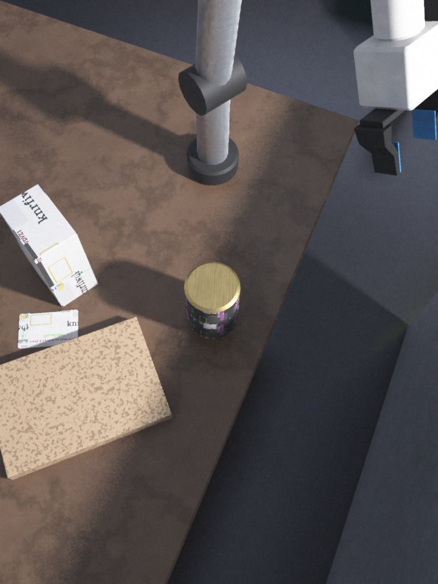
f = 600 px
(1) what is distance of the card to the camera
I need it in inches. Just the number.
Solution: 34.6
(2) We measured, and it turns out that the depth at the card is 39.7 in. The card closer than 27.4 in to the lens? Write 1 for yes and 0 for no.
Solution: 0
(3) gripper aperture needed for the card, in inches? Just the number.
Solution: 2.3
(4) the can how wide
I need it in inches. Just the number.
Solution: 3.1
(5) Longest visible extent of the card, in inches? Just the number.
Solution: 3.8
